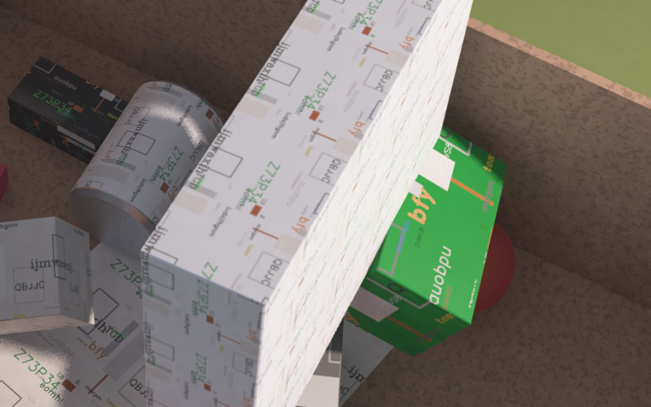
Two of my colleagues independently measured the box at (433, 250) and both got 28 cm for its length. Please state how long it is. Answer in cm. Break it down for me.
Physical size = 28.0 cm (given)
No estimate is needed, so the answer is 28.0 cm.
